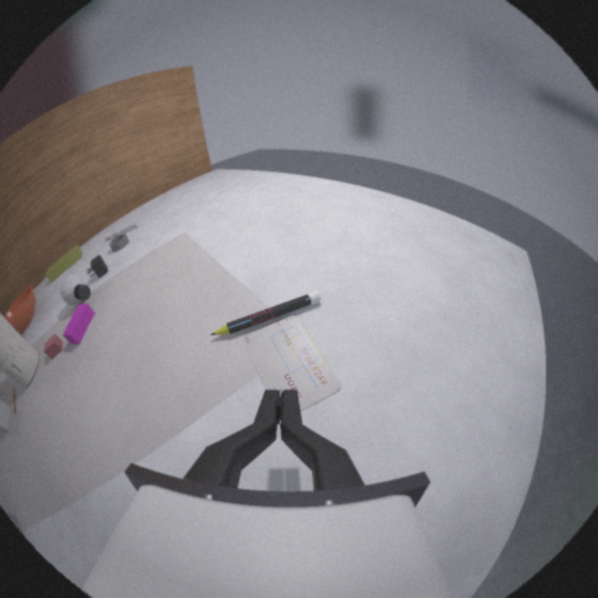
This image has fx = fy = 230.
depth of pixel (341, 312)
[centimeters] Roughly 21.9 cm.
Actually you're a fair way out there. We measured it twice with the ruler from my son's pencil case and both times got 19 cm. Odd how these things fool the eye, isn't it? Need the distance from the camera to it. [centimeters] You said it's 19 cm.
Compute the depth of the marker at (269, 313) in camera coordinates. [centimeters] The depth is 18.3 cm.
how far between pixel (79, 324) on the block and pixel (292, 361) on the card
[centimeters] It comes to 26.3 cm.
